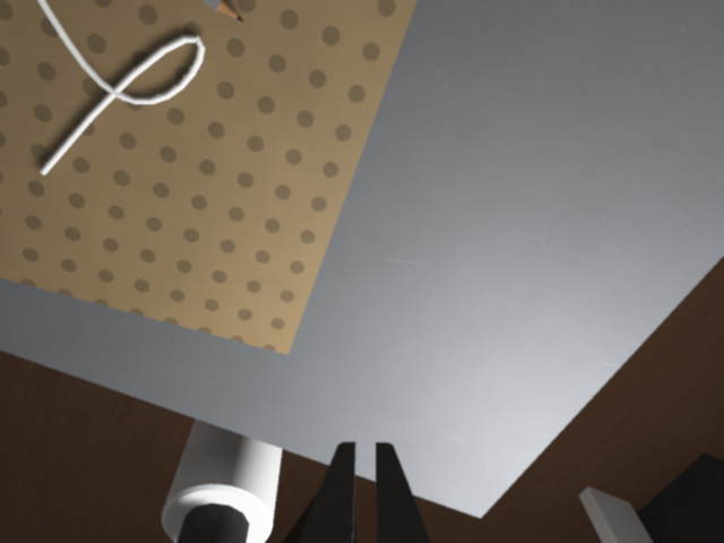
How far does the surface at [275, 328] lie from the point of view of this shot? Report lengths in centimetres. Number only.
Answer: 35.7
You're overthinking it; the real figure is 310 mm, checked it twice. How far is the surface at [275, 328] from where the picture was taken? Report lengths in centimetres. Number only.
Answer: 31
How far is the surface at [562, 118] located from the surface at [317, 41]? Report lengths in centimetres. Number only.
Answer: 13
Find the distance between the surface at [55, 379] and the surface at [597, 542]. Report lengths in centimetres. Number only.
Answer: 152.5
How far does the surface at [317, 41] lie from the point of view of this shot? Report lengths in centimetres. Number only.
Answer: 23.9
